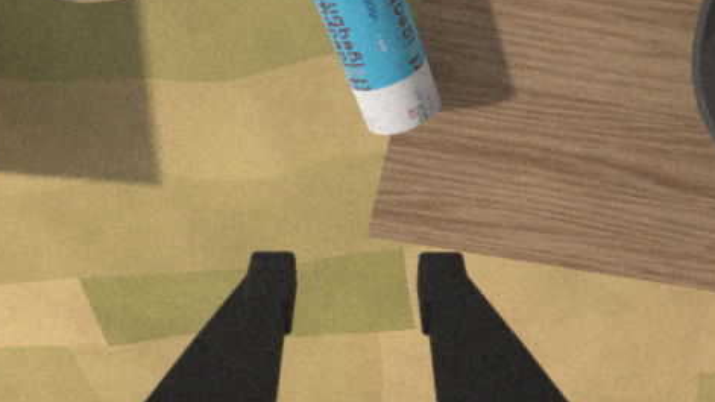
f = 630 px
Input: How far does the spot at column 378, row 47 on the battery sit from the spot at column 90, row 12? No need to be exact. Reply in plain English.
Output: That's roughly 13 cm.
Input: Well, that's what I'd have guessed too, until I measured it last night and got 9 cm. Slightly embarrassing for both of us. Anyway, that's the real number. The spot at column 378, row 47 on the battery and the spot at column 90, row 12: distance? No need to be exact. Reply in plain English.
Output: It comes to 9 cm.
